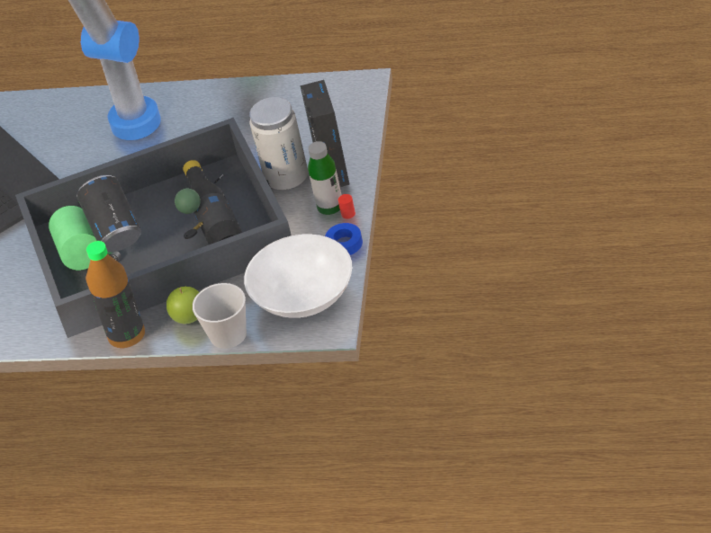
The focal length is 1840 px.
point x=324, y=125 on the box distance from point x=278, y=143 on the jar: 0.09 m
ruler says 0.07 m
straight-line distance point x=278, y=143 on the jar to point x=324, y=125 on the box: 0.07 m
